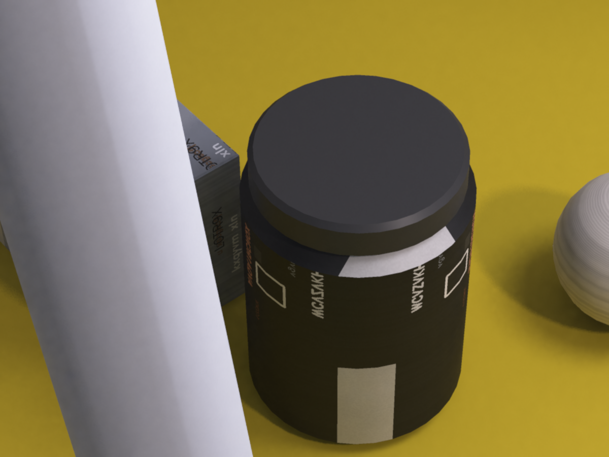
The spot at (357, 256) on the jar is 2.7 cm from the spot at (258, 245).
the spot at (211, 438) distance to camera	28.6 cm.
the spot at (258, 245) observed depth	43.6 cm.
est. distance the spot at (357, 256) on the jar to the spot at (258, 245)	2.7 cm.
